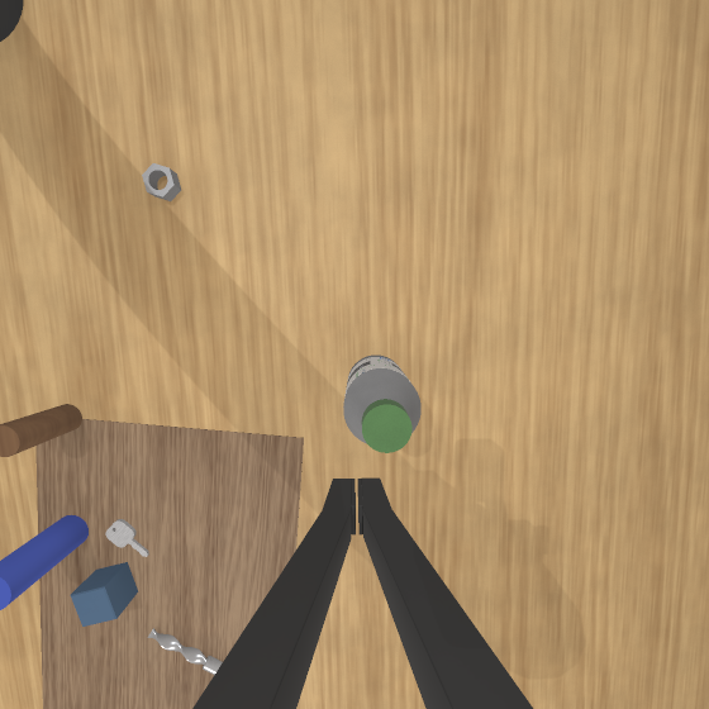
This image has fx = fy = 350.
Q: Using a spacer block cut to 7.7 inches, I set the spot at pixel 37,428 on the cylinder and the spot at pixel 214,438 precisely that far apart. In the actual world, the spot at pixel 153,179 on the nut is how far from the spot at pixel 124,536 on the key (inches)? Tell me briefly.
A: 19 inches
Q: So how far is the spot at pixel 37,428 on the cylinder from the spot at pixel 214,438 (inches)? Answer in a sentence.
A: I get 7.7 inches.
